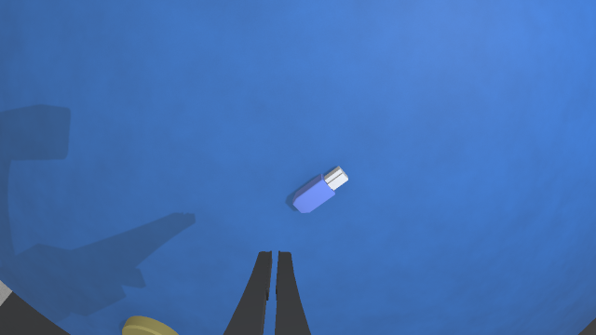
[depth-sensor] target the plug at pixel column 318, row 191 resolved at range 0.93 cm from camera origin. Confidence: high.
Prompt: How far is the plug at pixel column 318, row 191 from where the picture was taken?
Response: 0.93 cm can't be right. It looks like about 23 cm.

